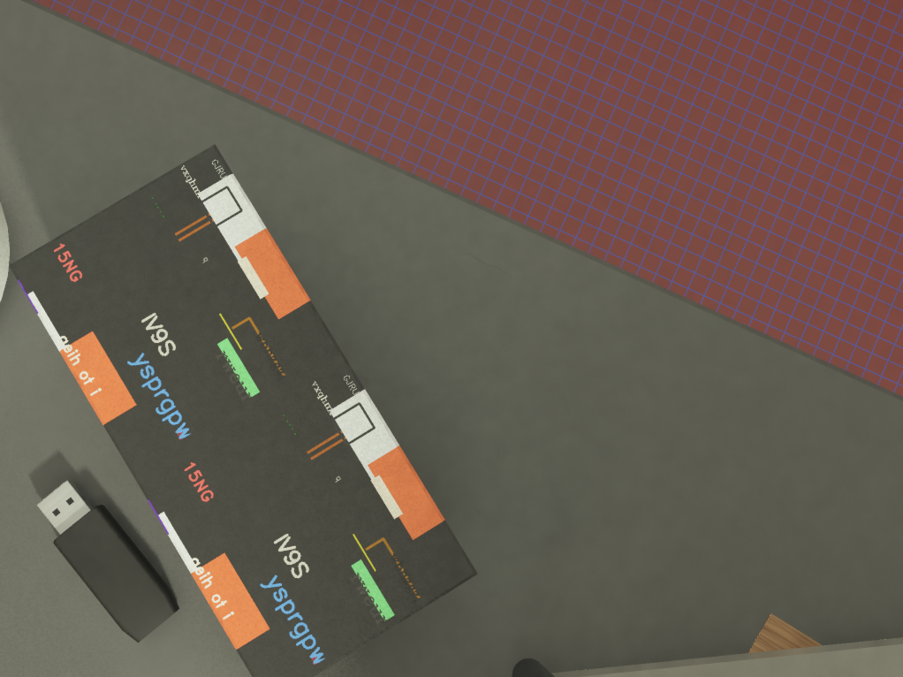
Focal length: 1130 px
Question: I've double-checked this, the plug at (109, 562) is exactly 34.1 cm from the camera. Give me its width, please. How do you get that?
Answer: Depth = 34.1 cm, as given
Opposite edges: (81, 578), (130, 539)
Size in pixels = √((130 − 81)² + (578 − 539)²) = 63 px
True size = depth × size in pixels ÷ focal length = 34.1 × 63 ÷ 1130 = 1.9 cm
